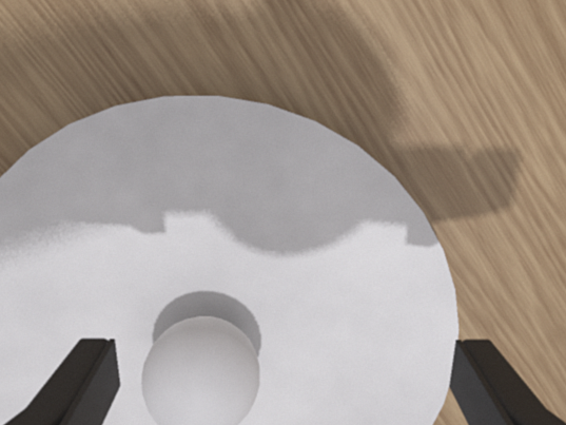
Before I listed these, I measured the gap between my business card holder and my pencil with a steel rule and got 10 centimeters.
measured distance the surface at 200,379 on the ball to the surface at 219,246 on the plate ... 7 centimeters
